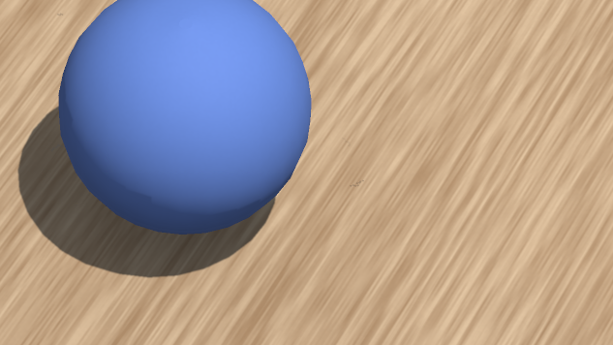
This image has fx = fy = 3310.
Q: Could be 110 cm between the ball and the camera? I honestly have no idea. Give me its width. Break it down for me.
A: Depth: about 60.8 cm
Opposite edges: (92, 23), (278, 192)
Apparent span = sqrt((278 - 92)^2 + (192 - 23)^2) = 251 px
True span = depth * apparent span / focal length = 60.8 * 251 / 3310 = 4.6 cm
